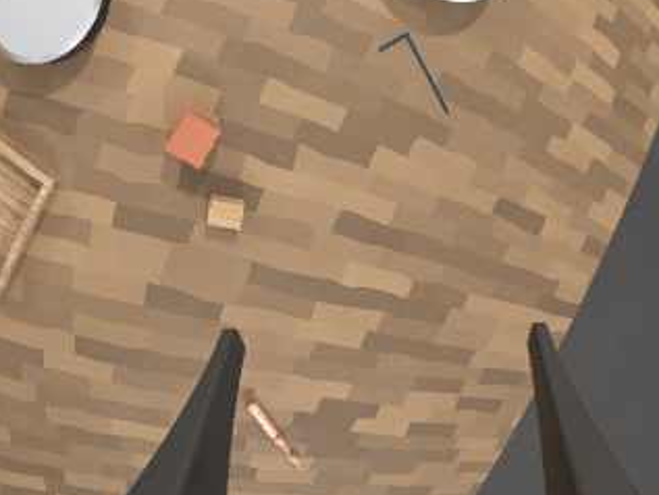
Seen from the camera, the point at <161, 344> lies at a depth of 38 cm.
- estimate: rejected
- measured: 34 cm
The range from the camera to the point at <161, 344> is 34 cm.
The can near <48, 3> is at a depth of 22 cm.
